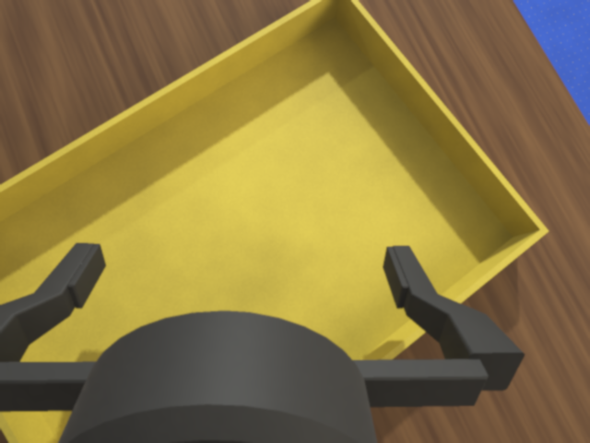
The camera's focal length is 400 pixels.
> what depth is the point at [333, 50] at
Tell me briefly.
Somewhere near 0.191 m.
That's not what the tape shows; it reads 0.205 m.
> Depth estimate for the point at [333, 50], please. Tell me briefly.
0.205 m, going by the figure you gave.
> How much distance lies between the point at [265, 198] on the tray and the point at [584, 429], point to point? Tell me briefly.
Straight line: 0.177 m.
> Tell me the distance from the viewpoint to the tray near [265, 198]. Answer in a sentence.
The depth is 0.187 m.
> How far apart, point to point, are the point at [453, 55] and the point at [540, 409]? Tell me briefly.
Straight line: 0.176 m.
